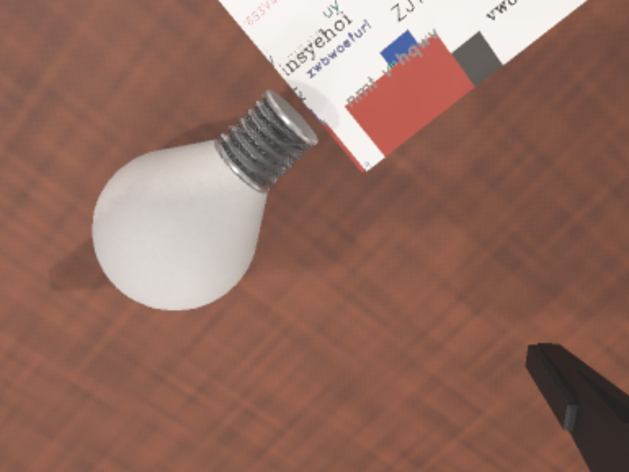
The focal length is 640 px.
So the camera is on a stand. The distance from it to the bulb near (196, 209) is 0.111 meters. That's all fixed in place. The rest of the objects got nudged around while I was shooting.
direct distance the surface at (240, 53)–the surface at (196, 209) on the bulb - 0.037 meters
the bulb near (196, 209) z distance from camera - 0.111 meters
